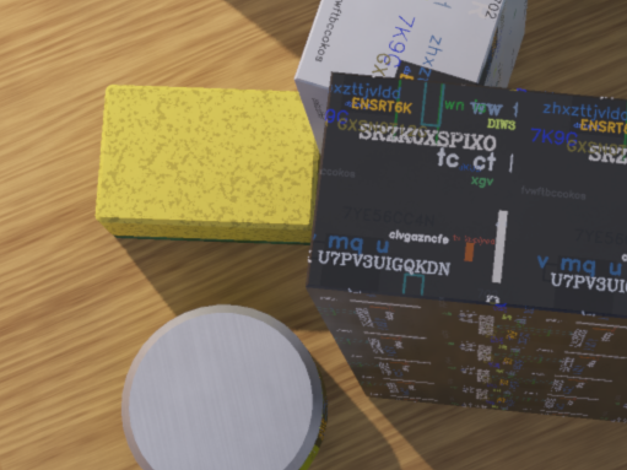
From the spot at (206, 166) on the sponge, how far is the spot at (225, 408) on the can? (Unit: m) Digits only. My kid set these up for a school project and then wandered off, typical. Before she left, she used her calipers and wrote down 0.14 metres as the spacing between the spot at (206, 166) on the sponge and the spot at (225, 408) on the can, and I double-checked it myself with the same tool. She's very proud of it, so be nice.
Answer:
0.14
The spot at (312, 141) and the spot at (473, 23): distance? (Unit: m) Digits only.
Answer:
0.188
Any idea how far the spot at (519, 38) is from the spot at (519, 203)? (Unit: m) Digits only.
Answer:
0.409
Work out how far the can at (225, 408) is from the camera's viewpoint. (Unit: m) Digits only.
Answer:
0.998
